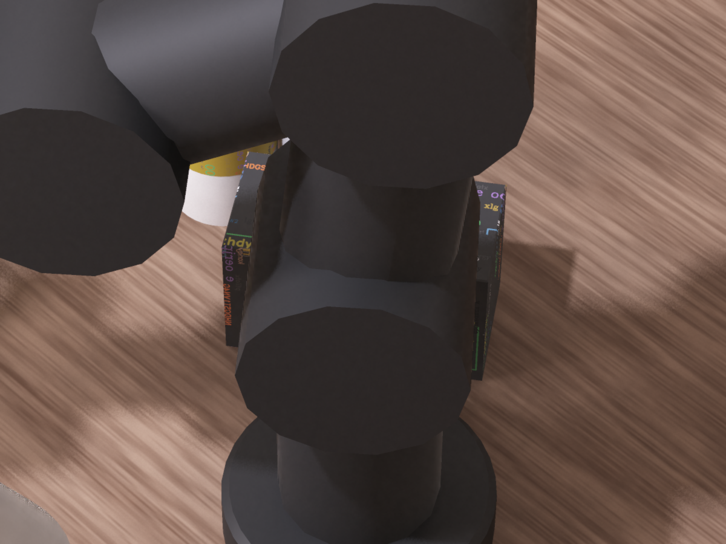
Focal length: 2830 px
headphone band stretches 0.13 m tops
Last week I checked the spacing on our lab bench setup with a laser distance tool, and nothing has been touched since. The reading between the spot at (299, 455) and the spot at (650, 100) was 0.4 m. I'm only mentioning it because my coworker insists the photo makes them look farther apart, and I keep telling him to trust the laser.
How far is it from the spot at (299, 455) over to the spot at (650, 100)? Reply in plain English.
From the spot at (299, 455) to the spot at (650, 100) it is 0.4 m.
